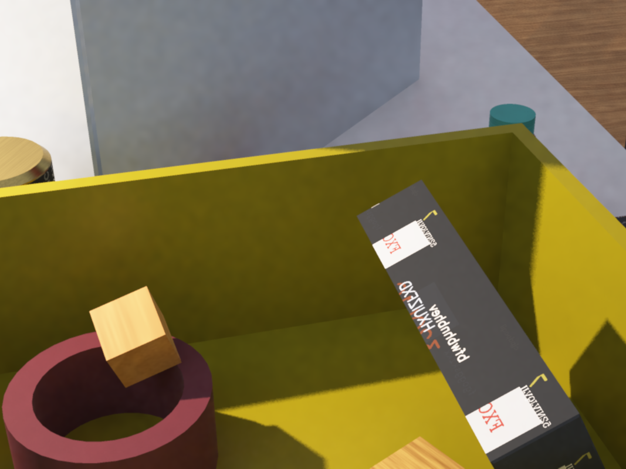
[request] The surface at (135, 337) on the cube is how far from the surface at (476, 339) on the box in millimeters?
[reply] 182 mm
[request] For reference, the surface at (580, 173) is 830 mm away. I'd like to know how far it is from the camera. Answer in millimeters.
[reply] 830 mm
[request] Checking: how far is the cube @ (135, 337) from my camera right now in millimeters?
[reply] 525 mm
